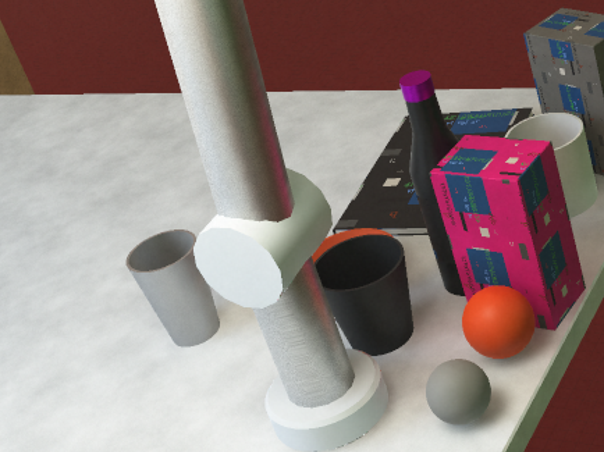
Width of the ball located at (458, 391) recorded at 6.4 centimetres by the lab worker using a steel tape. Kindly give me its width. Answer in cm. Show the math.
True size ~ 6.4 cm (your figure)
Answer: 6.4 cm
